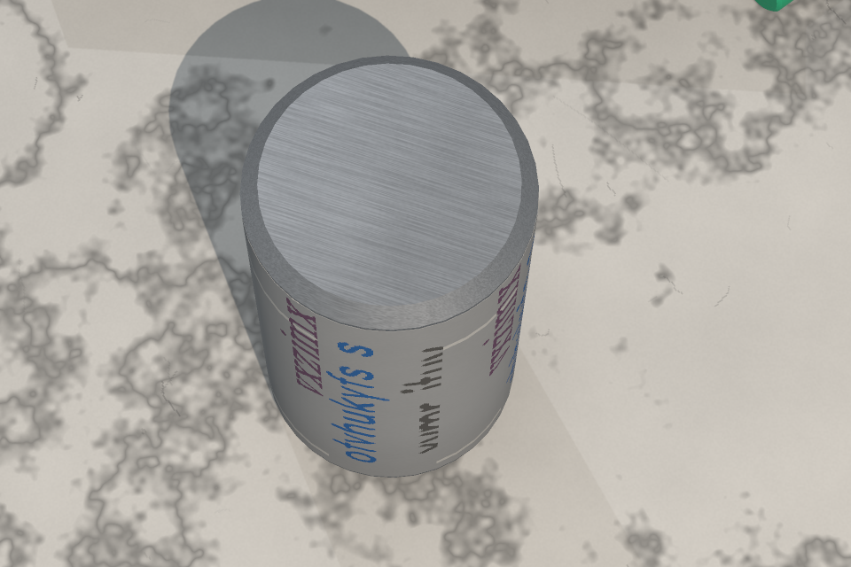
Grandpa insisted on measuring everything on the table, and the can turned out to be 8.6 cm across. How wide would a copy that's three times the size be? 25.8 cm
